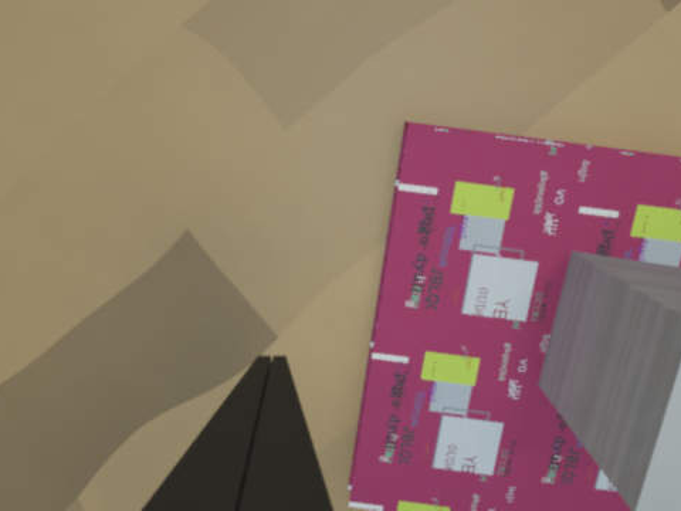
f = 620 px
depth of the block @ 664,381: 152 millimeters
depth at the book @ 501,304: 221 millimeters
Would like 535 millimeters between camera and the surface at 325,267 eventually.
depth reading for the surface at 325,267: 230 millimeters
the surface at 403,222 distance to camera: 214 millimeters
